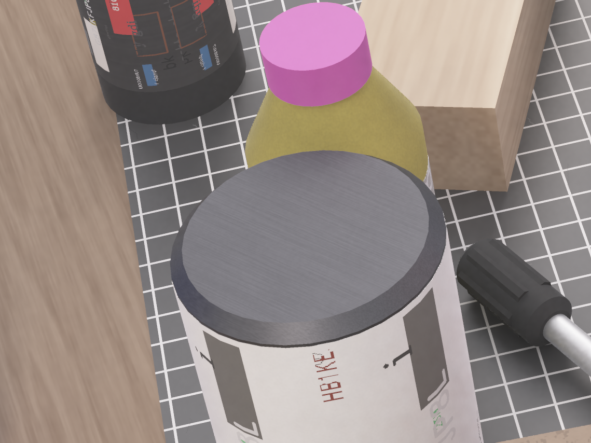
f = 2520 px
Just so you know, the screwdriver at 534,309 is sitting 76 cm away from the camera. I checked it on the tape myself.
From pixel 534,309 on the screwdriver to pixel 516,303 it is 0.7 cm.
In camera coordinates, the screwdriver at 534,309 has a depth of 76 cm.
